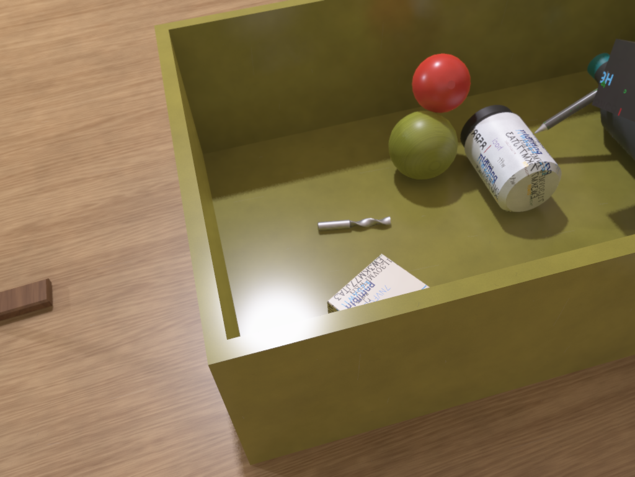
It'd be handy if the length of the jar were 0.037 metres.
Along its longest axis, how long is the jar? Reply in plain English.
The longest visible dimension of the jar is 0.121 metres.
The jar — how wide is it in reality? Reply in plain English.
The width across the jar works out to 0.066 metres.
